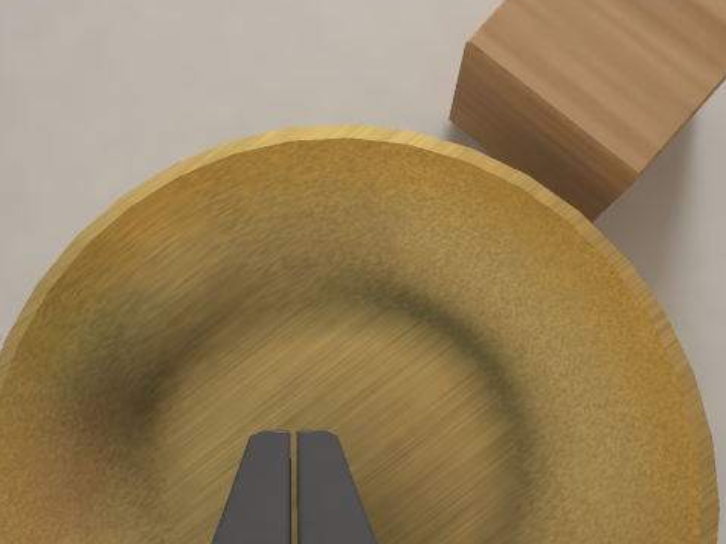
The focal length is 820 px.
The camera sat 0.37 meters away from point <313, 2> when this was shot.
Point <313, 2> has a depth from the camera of 0.37 meters.
